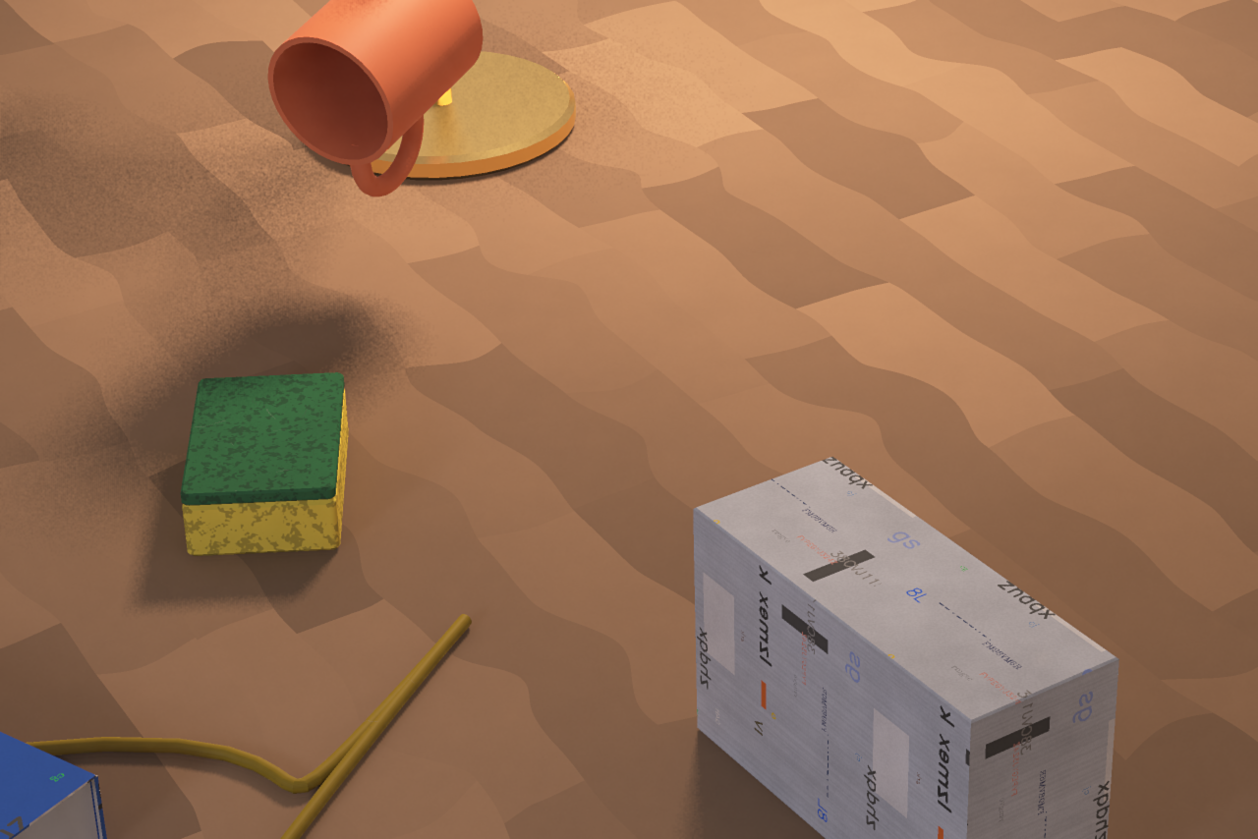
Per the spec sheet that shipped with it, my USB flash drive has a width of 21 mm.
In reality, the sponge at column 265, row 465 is 70 mm wide.
